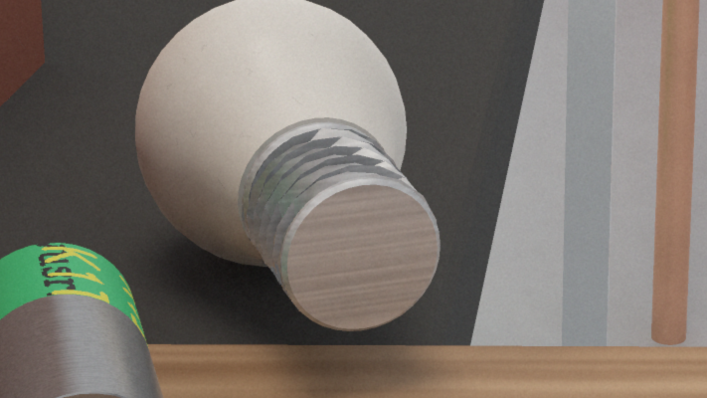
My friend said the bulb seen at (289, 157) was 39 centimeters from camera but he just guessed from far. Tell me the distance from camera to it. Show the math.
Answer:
Physical size ≈ 4.3 cm
Edges: (234, 261), (374, 46)
Size in the image = √((374 − 234)² + (261 − 46)²) = 257 px
Focal length ≈ 2350 px
Depth = focal length × physical size ÷ size in the image = 2350 × 4.3 ÷ 257 = 39.3 cm
